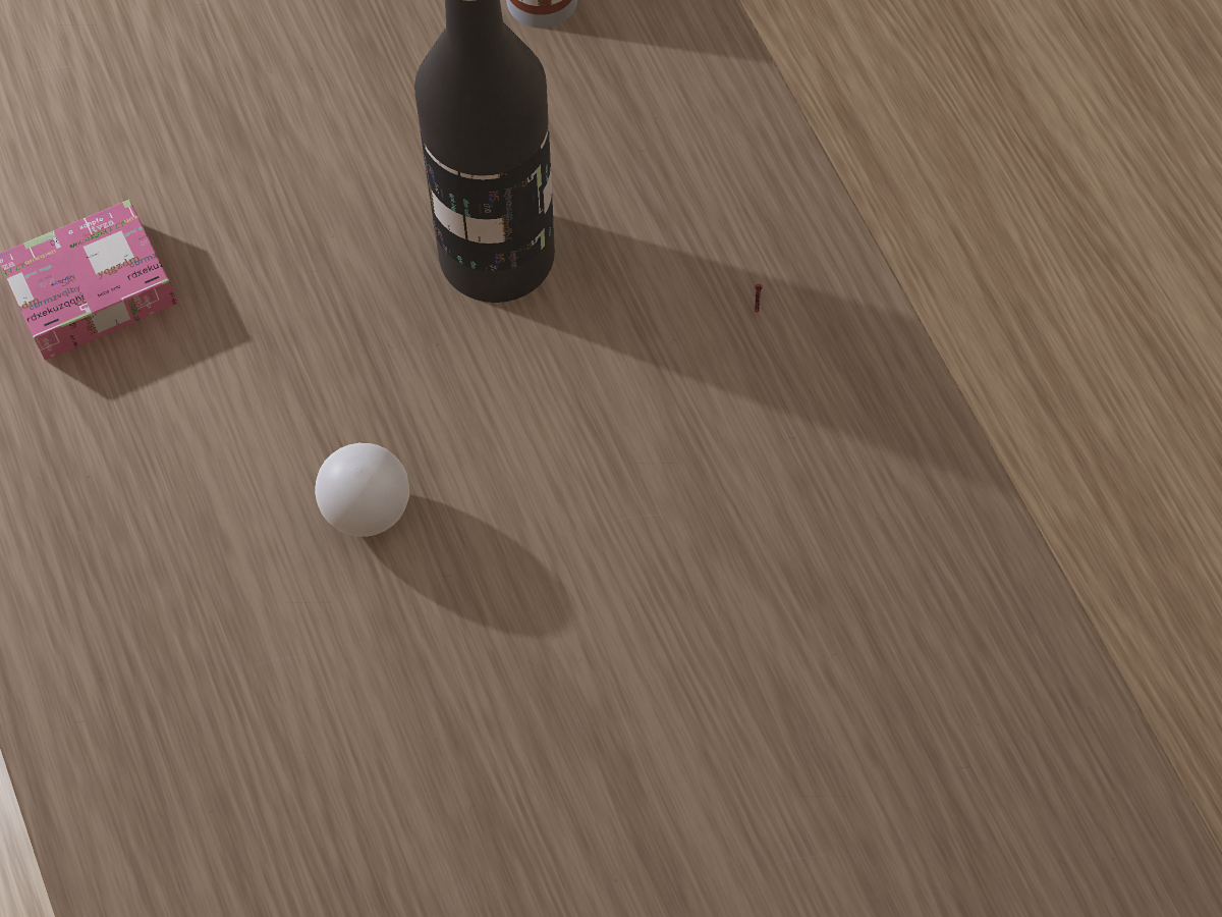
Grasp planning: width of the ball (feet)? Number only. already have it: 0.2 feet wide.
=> 0.2
